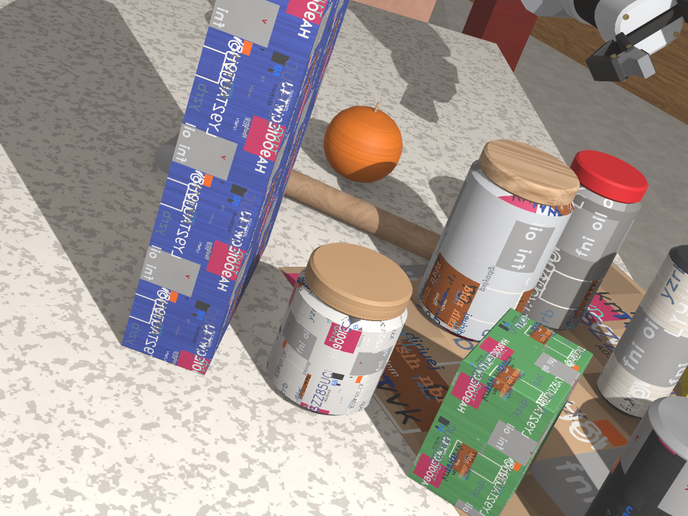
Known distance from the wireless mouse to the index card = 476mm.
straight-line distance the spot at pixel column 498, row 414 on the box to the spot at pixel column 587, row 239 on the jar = 265mm.
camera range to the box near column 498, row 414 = 629mm.
